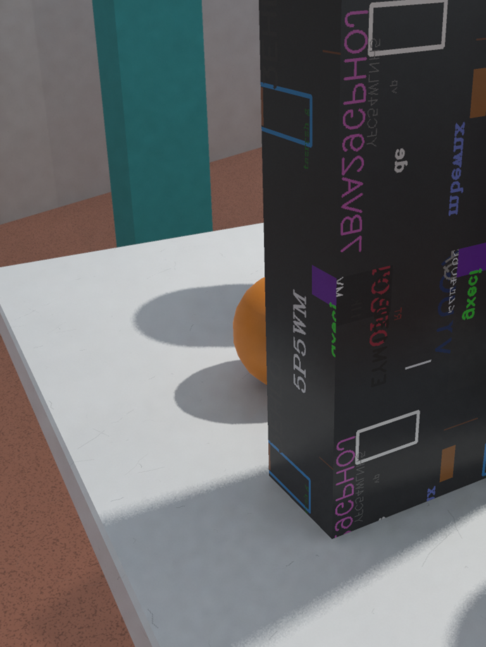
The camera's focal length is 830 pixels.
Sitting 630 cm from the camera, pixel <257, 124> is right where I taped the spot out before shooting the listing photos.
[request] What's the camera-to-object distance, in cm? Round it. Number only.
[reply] 630
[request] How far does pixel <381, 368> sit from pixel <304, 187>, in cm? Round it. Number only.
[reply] 9
